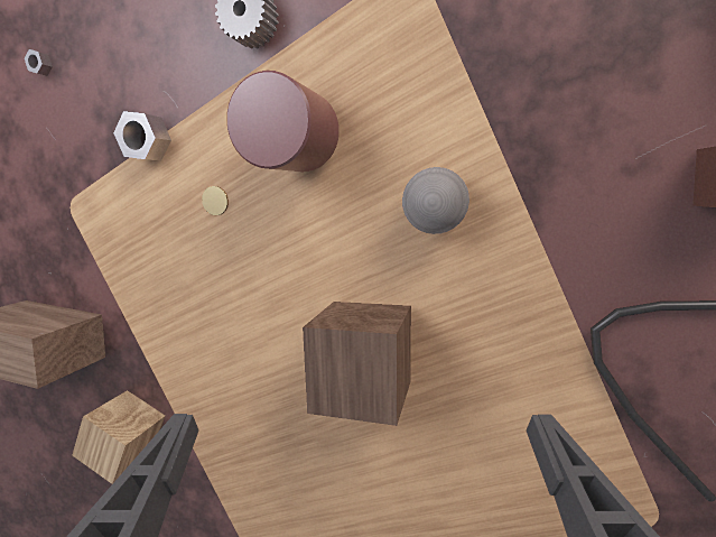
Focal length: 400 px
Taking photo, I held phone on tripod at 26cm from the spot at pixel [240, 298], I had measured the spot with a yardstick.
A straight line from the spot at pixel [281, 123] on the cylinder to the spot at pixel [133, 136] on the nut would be 13cm long.
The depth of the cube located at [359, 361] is 19cm.
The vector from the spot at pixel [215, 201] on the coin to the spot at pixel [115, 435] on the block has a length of 17cm.
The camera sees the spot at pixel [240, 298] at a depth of 26cm.
